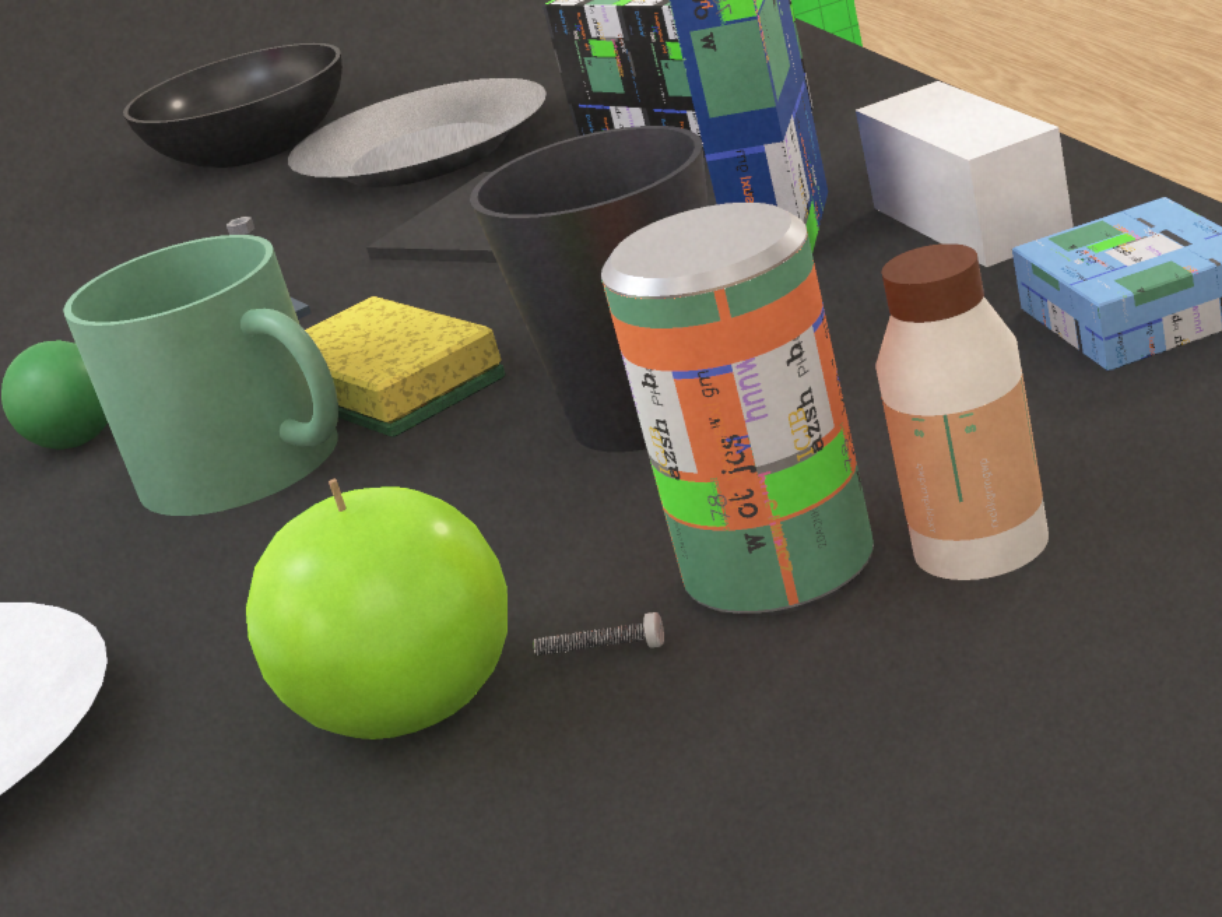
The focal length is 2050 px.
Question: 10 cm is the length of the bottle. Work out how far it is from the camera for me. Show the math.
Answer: Actual size ≈ 10.0 cm, as given
Opposite edges: (926, 246), (986, 576)
Apparent size = √((986 - 926)² + (576 - 246)²) = 335 px
Depth = focal length × actual size / apparent size = 2050 × 10.0 / 335 = 61.2 cm
